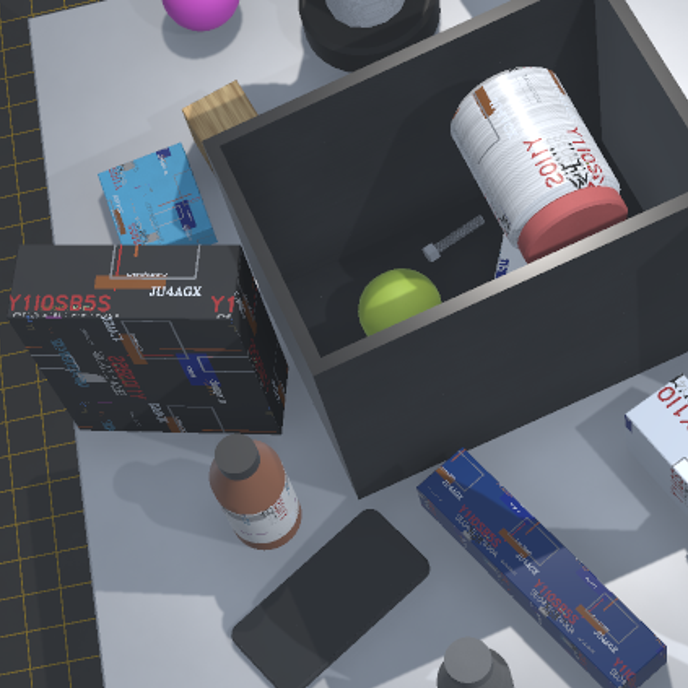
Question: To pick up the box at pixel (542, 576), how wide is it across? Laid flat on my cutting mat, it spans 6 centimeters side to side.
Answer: 6 centimeters

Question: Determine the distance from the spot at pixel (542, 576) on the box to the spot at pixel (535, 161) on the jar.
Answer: about 35 centimeters

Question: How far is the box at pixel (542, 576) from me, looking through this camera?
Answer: about 168 centimeters

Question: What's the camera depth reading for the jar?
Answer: about 160 centimeters

